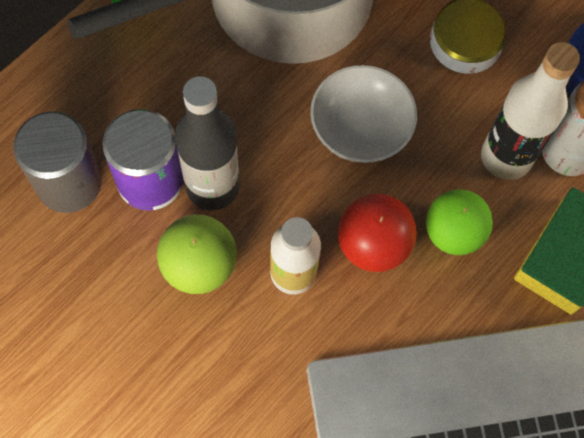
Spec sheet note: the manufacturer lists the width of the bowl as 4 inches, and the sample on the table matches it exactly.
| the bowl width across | 4 inches. |
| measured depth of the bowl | 39 inches. |
